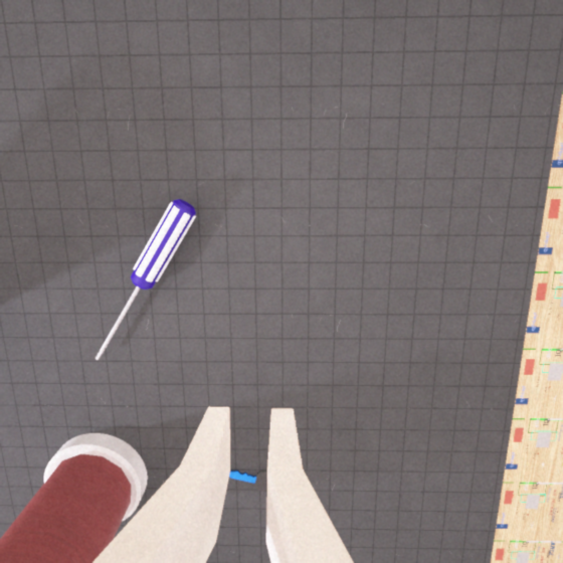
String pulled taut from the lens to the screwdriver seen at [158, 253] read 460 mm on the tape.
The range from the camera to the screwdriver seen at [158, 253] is 460 mm.
